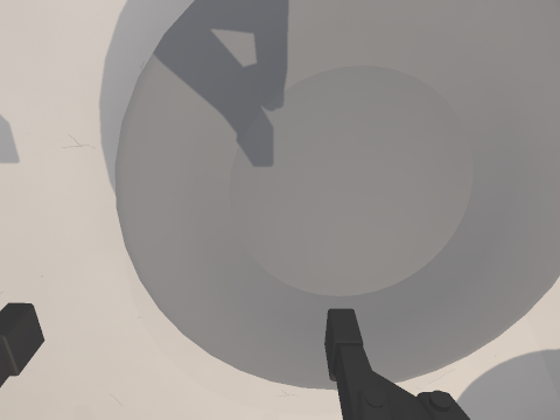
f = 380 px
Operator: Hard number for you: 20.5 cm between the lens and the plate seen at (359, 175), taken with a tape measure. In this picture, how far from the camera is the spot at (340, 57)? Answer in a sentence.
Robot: That's 17.9 cm.
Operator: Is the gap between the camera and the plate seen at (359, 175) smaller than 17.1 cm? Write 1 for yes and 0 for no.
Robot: 0
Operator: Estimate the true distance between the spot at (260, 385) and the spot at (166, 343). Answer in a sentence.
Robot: It comes to 7.4 cm.
